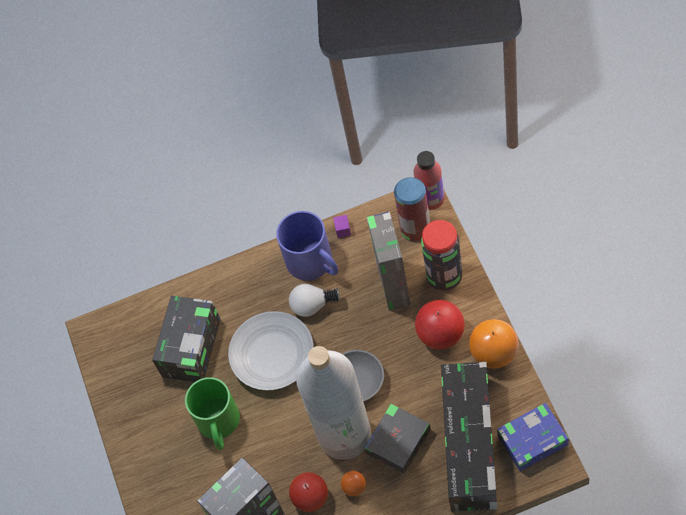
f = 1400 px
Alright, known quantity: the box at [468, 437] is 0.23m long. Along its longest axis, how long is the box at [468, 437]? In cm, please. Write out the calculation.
Physical span = 23.0 cm (given)
Answer: 23.0 cm
